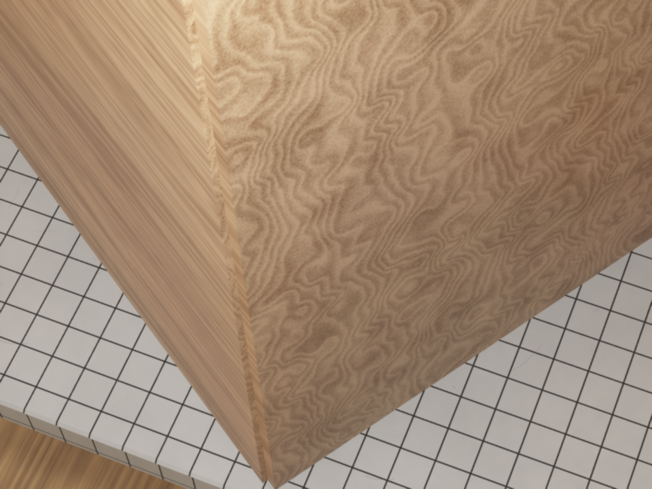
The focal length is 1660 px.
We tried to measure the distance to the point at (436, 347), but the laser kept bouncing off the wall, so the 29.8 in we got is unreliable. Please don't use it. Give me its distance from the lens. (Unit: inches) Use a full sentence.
In camera coordinates, the point at (436, 347) has a depth of 35.4 in.
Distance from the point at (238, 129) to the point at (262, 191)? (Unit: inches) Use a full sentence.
Between the point at (262, 191) and the point at (238, 129), the distance is 2 in.
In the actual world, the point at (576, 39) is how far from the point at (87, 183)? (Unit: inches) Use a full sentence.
The 3D distance between the point at (576, 39) and the point at (87, 183) comes to 11.3 in.
